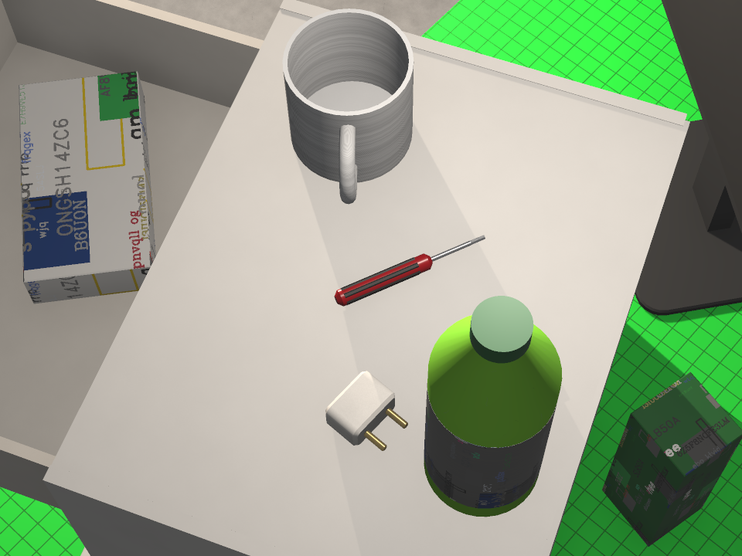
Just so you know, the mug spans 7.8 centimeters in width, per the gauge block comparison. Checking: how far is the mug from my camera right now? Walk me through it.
True size = 7.8 cm (from the question)
Edges: (287, 106), (412, 106)
Apparent size = 412 − 287 = 125 px
Focal length ≈ 1450 px
Distance from the camera = focal length × true size / apparent size = 1450 × 7.8 / 125 = 90.5 cm
